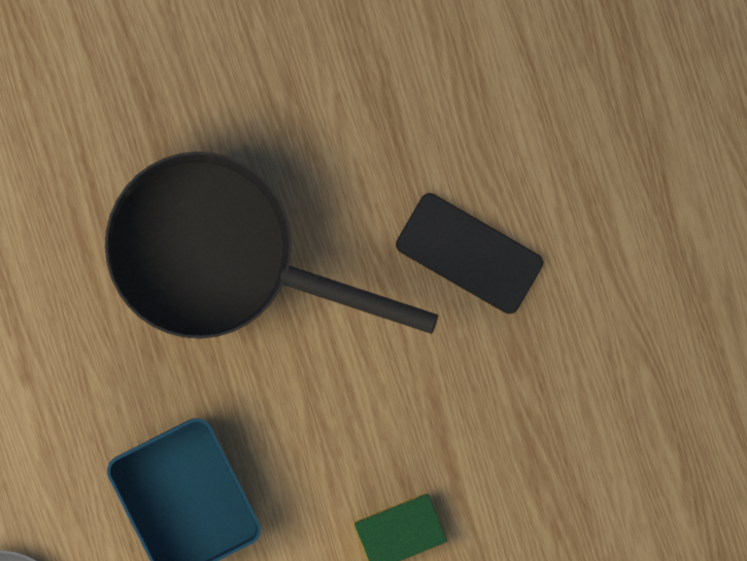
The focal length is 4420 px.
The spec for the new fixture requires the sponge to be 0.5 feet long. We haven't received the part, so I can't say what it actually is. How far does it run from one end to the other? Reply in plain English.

Along its longest axis, the sponge measures 0.3 feet.

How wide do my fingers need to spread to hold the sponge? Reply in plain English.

The span of the sponge from edge to edge is 0.2 feet.

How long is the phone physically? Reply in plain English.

The overall length of the phone works out to 0.5 feet.

